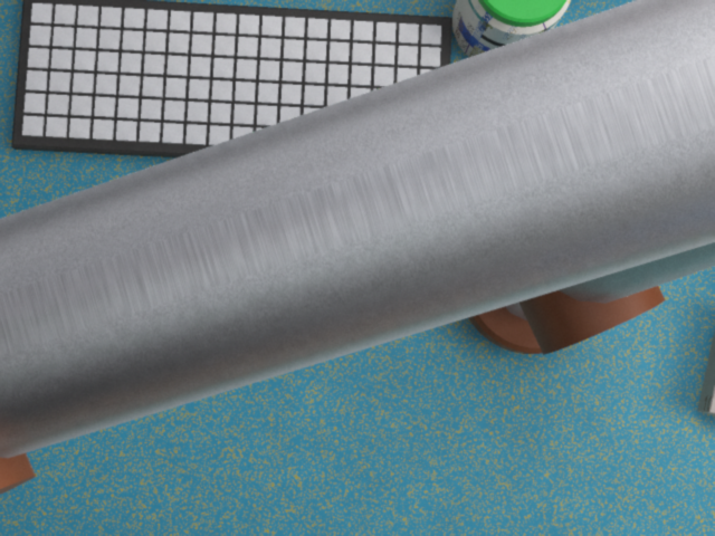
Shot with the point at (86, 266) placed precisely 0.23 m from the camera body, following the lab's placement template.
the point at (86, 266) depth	0.23 m
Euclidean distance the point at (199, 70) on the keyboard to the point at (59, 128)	0.096 m
